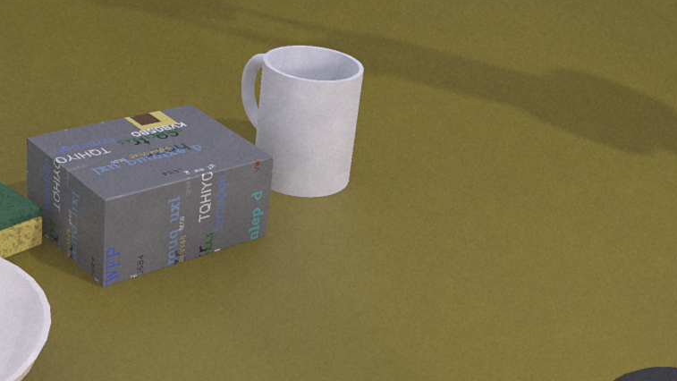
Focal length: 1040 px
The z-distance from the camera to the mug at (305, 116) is 71.4 cm.
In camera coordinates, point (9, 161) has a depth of 74 cm.
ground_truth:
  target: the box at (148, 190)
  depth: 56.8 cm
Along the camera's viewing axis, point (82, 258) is 58.7 cm out.
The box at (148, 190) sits 56.8 cm from the camera.
